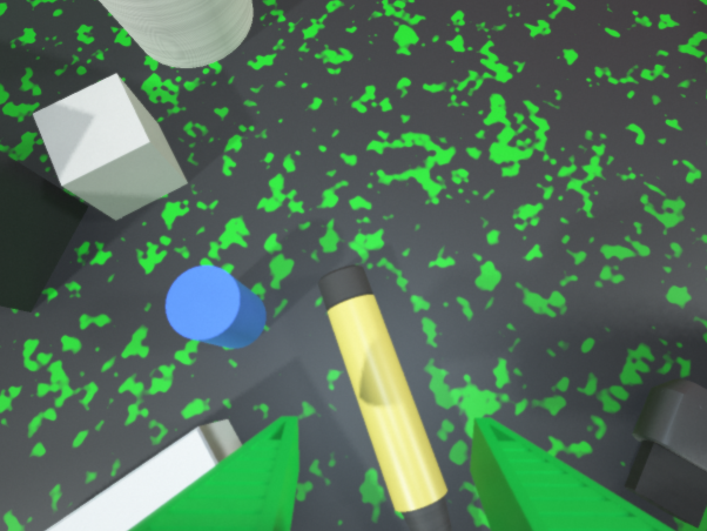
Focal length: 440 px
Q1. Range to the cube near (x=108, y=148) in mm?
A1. Approximately 153 millimeters.

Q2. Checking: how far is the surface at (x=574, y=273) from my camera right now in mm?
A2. Approximately 169 millimeters.

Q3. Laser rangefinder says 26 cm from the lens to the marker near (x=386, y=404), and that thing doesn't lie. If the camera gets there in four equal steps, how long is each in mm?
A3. 65 millimeters.

